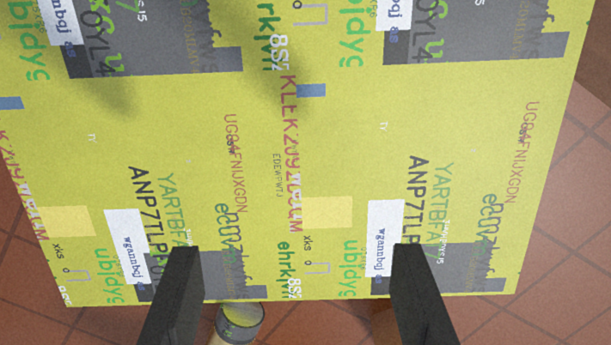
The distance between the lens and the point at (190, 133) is 19.7 centimetres.
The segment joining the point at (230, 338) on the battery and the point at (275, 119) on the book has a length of 12.8 centimetres.
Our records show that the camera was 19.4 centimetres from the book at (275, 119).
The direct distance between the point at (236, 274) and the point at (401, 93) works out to 12.7 centimetres.
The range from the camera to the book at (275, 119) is 19.4 centimetres.
